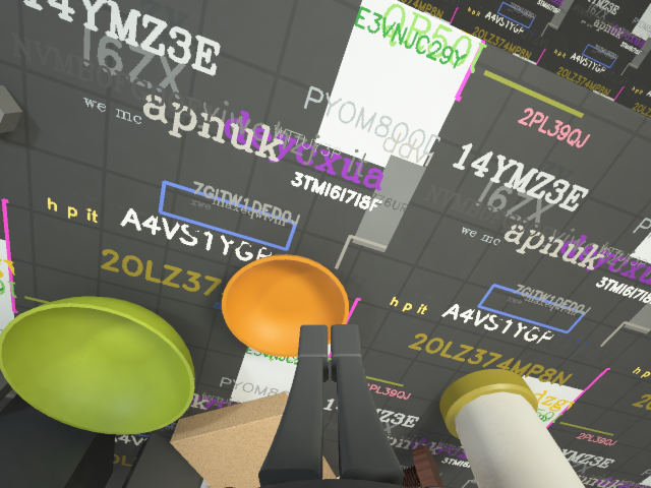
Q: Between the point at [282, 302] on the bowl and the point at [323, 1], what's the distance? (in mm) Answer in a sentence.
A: The direct distance between the point at [282, 302] on the bowl and the point at [323, 1] works out to 205 millimeters.
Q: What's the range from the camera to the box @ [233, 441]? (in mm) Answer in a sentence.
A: The z-distance from the camera to the box @ [233, 441] is 315 millimeters.
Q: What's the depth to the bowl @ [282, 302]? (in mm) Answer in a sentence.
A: The camera is separated from the bowl @ [282, 302] by 267 millimeters.
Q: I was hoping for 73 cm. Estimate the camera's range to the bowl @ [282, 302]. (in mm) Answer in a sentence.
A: The range from the camera to the bowl @ [282, 302] is 267 millimeters.
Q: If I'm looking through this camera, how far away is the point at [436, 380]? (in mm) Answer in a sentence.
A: The point at [436, 380] has a depth from the camera of 320 millimeters.
